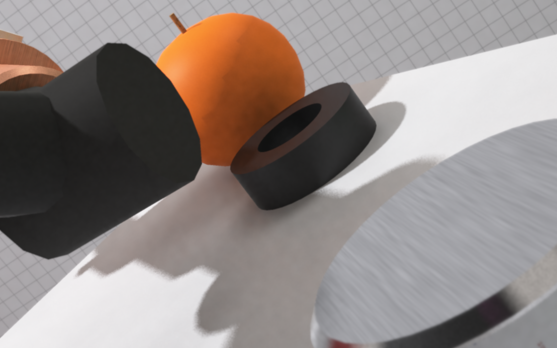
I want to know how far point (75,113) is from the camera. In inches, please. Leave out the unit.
14.9
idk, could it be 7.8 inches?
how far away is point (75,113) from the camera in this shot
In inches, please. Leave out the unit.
14.9
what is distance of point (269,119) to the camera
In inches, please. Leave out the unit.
20
